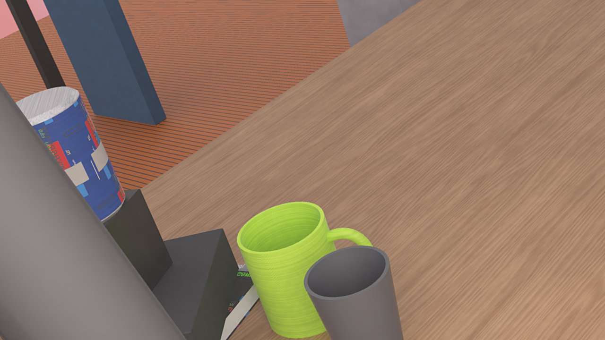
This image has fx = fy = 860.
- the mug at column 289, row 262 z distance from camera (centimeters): 74
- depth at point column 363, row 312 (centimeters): 64
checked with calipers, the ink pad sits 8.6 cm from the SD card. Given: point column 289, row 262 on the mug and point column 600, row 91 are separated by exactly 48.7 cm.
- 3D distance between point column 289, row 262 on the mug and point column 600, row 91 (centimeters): 48.7
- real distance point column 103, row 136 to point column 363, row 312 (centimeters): 266.5
